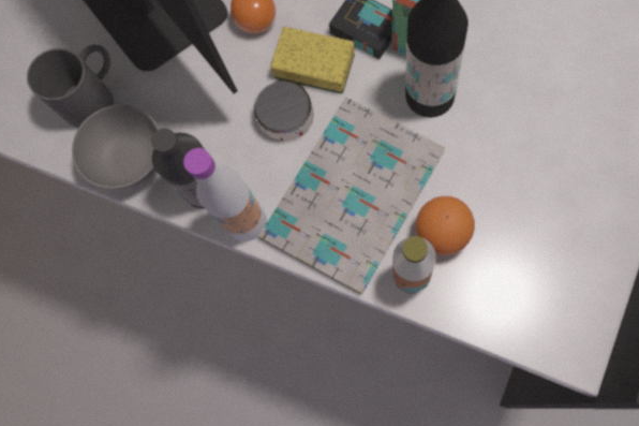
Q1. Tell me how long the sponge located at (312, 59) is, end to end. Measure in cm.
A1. 11.6 centimetres

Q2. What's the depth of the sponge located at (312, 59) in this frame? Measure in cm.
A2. 93.9 centimetres

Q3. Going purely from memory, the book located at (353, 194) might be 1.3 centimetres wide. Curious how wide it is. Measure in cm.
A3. 16.8 centimetres

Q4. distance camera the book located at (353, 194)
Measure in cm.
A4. 91.1 centimetres

